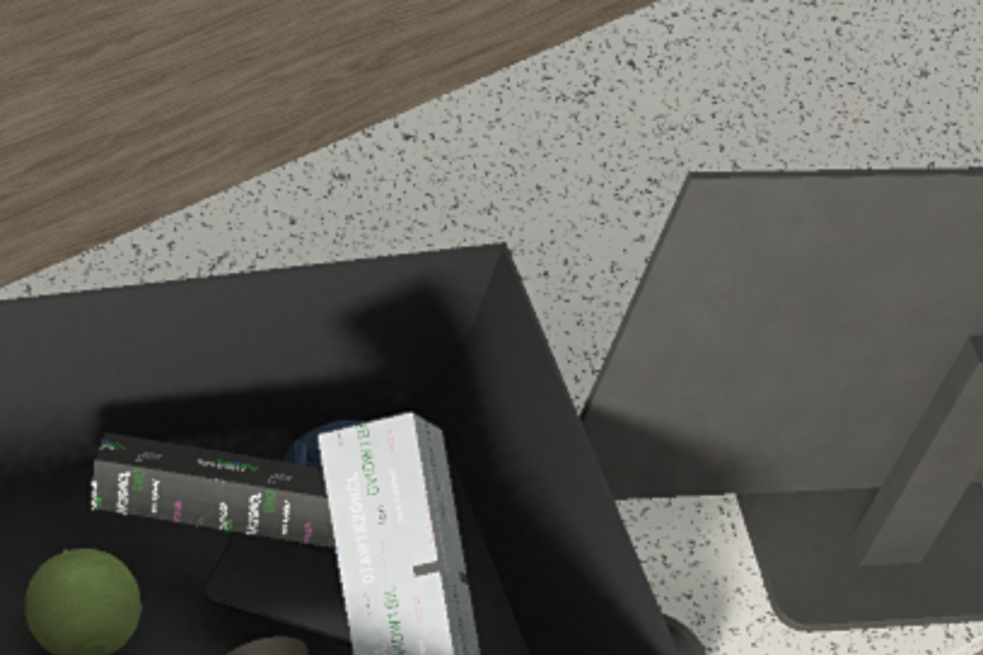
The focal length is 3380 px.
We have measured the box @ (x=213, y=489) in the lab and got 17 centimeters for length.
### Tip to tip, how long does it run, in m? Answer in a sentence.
The stated value is 0.17 m.

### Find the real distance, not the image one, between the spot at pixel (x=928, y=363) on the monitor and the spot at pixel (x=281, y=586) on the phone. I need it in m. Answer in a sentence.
It comes to 0.5 m.

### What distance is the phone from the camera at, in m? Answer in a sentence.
The camera is 2.47 m from the phone.

